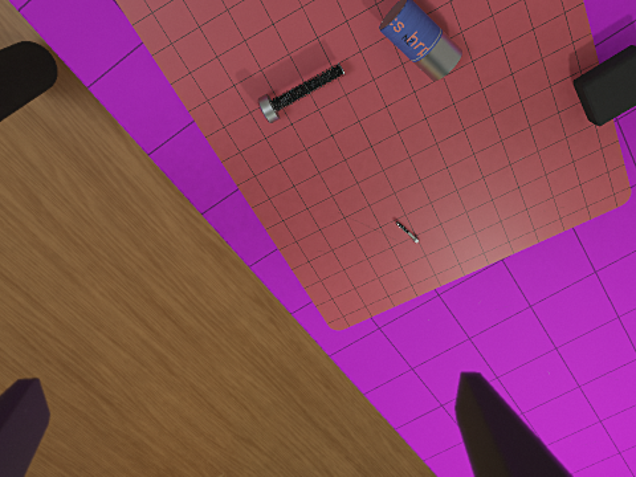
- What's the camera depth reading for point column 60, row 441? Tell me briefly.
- Point column 60, row 441 is at a depth of 55.8 inches.
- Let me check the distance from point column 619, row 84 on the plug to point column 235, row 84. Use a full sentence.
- Measured in 3D, the distance from point column 619, row 84 on the plug to point column 235, row 84 is 10.1 inches.
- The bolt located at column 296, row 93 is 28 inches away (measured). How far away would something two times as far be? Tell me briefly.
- It works out to 56 inches.
